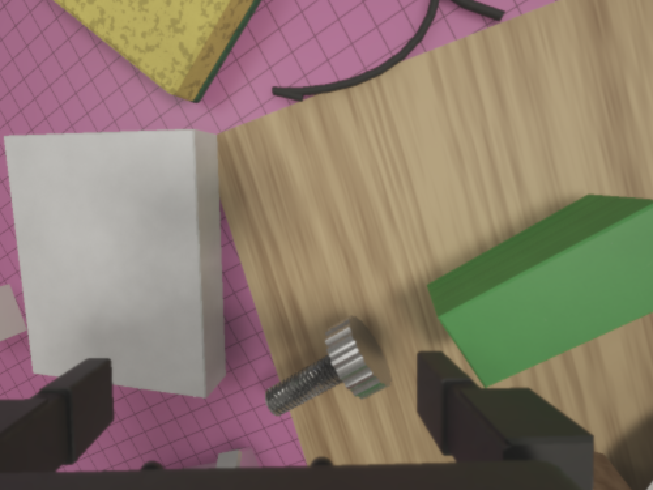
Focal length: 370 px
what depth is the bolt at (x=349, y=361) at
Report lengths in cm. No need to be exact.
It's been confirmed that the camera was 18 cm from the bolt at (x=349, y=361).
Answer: 18
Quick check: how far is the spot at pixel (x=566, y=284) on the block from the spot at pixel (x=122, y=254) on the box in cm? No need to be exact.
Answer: 21
